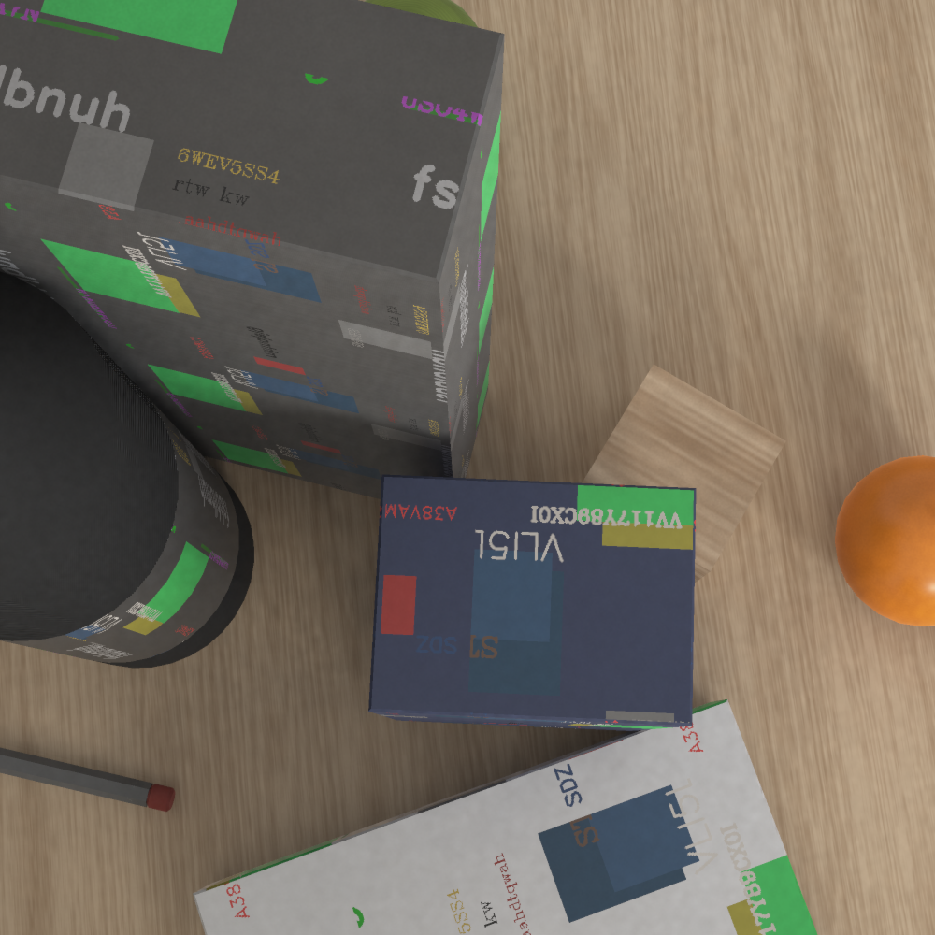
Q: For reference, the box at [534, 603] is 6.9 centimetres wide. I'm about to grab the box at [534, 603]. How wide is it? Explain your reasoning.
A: Physical size = 6.9 cm (given)
No estimate is needed, so the answer is 6.9 cm.
